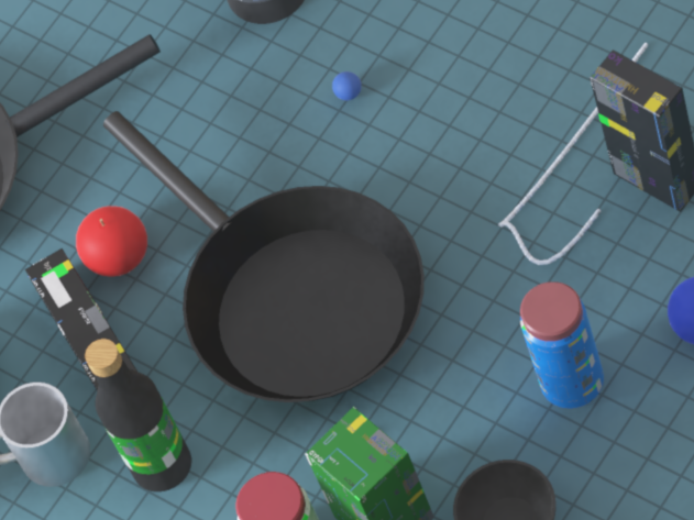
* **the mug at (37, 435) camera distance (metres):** 3.39
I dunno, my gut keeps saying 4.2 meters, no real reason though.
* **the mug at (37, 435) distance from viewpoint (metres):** 3.39
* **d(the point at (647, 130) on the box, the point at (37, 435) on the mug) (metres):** 0.67
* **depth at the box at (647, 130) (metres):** 3.27
